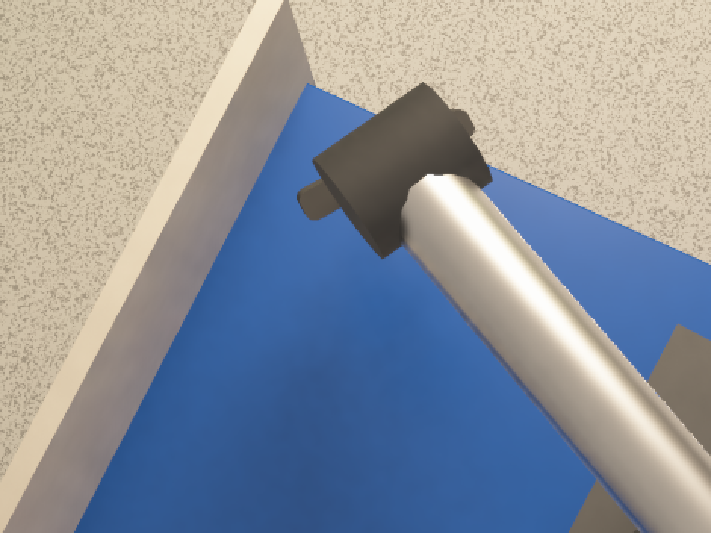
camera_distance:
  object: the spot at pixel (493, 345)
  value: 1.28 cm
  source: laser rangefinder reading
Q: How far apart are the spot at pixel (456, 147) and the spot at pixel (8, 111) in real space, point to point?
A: Roughly 1.27 metres
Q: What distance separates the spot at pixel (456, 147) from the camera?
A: Roughly 1.3 metres
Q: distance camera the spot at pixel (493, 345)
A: Roughly 1.28 metres. The 1.28 cm figure must have the wrong number or unit.
